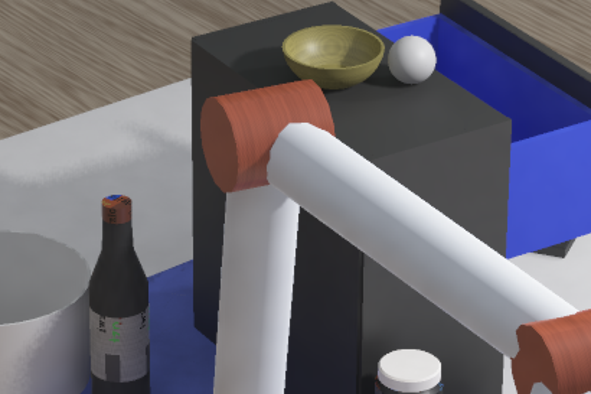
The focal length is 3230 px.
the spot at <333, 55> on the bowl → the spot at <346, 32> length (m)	0.03
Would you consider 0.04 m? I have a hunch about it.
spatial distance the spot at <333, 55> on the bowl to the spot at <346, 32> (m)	0.03
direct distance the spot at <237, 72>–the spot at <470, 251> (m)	0.62
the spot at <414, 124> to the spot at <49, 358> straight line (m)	0.45
